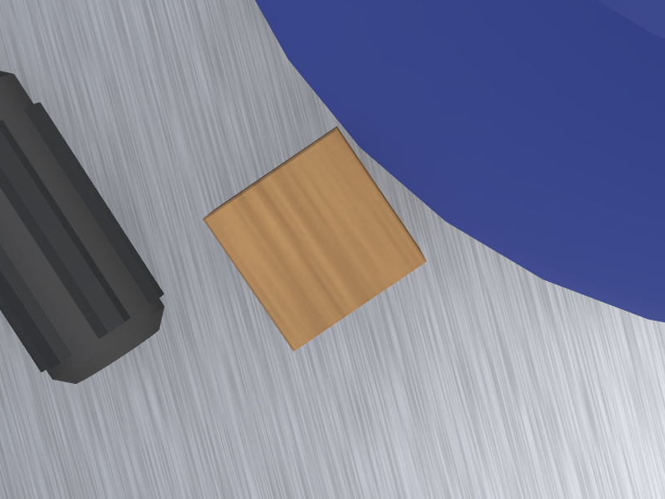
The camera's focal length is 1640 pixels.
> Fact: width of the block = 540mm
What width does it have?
540mm can't be right. It looks like about 28mm.
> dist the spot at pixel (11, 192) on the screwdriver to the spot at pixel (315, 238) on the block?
approx. 54mm
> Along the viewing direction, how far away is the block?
approx. 285mm
